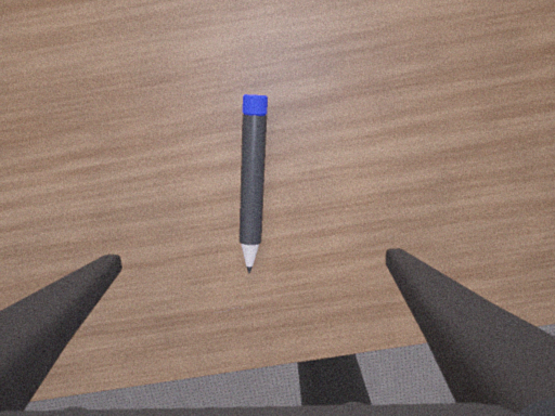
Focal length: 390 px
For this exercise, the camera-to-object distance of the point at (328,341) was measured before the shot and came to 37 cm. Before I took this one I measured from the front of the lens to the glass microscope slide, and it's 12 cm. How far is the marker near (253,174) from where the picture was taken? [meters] 0.305 m
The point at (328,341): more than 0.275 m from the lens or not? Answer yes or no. Yes
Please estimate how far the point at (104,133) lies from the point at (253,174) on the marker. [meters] 0.124 m
